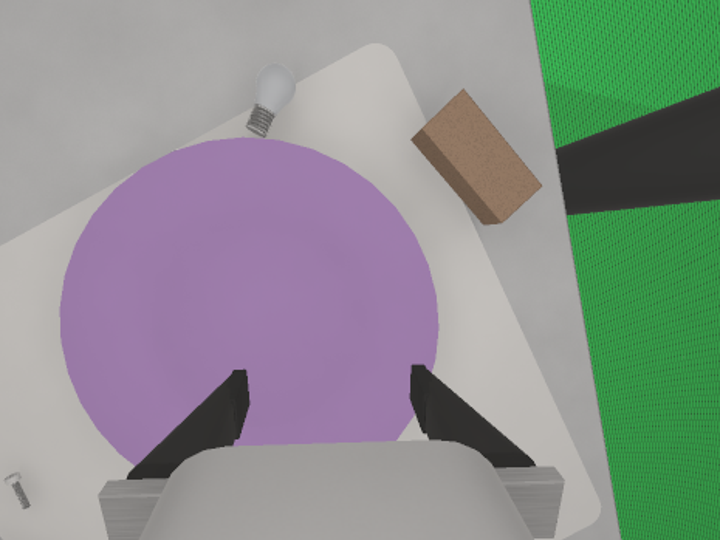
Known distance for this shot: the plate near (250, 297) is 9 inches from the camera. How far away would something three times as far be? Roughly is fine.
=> 27 inches
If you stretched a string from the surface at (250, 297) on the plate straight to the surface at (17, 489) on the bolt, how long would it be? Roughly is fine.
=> 7 inches
